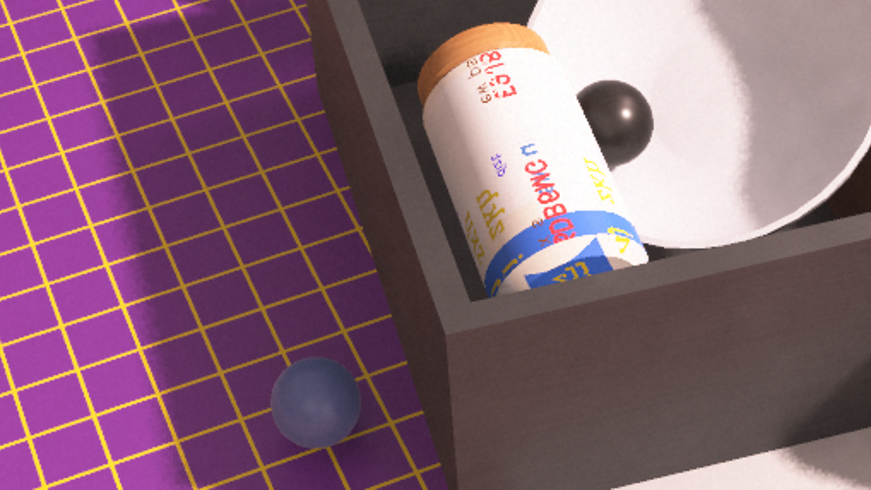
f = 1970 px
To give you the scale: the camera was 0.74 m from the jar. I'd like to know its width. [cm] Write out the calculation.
Distance from the camera = 74.0 cm (given)
Edges: (447, 187), (591, 133)
Size in pixels = sqrt((591 - 447)**2 + (187 - 133)**2) = 154 px
Actual size = distance from the camera * size in pixels / focal length = 74.0 * 154 / 1970 = 5.8 cm
